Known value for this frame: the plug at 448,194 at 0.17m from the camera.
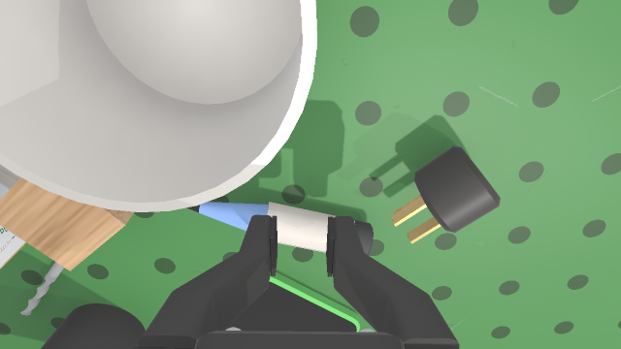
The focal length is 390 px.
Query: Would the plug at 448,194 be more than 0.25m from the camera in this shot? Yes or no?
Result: No.
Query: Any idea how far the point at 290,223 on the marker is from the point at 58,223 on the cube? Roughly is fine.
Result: 0.1m.
